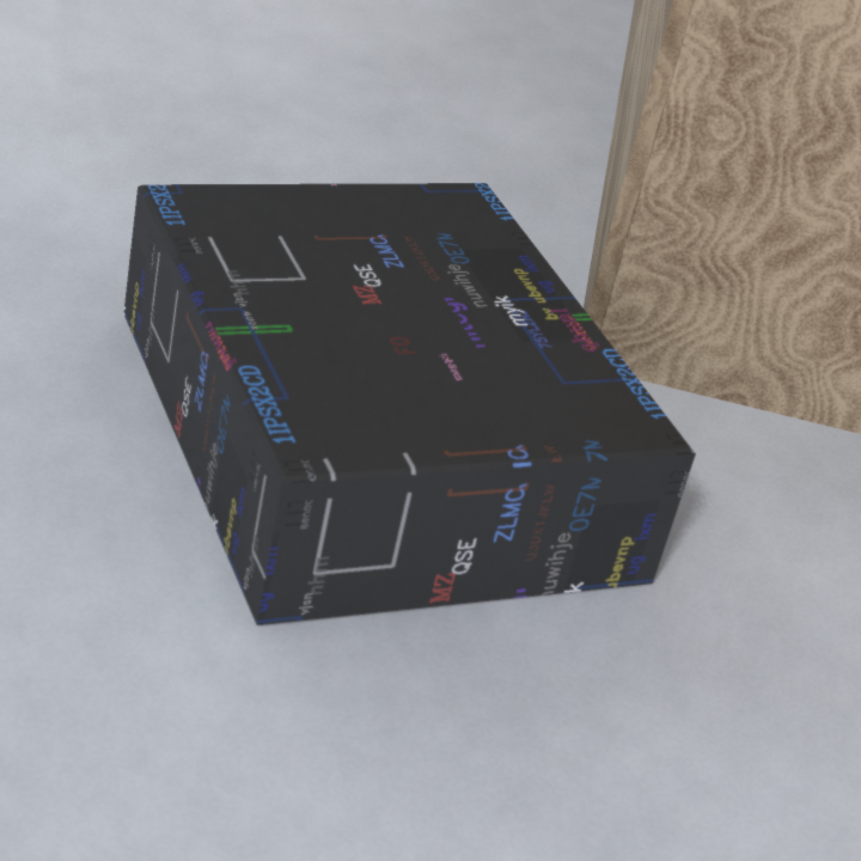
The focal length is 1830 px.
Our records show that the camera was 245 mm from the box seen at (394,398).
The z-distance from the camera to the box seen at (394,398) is 245 mm.
